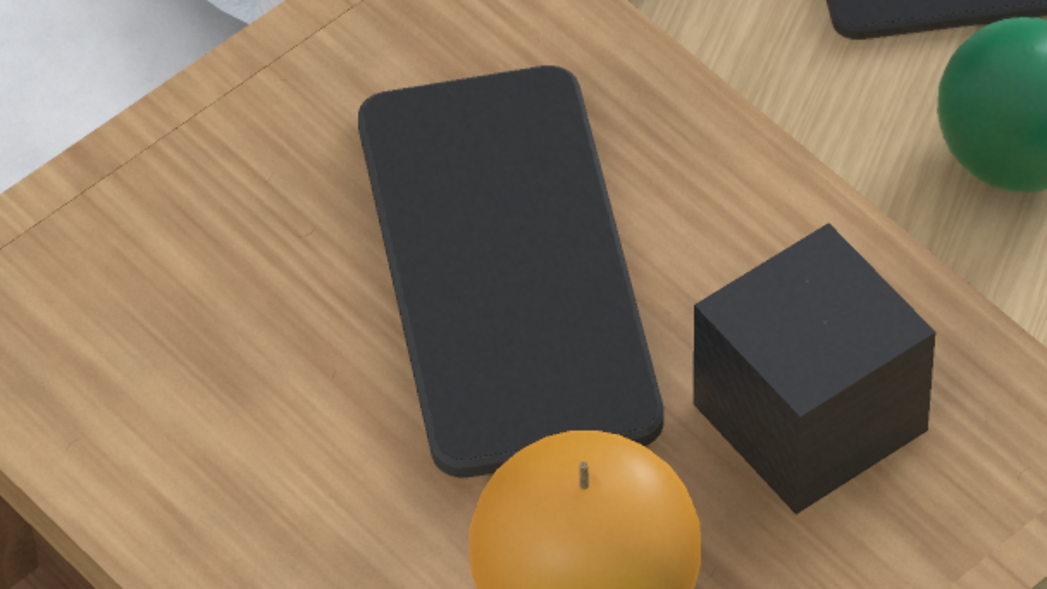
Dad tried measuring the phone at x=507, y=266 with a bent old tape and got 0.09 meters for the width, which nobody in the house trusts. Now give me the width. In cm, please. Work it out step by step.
Depth ≈ 146.2 cm
Opposite edges: (397, 294), (620, 244)
Apparent size = √((620 − 397)² + (294 − 244)²) = 229 px
Focal length ≈ 4880 px
Real size = depth × apparent size ÷ focal length = 146.2 × 229 ÷ 4880 = 6.9 cm
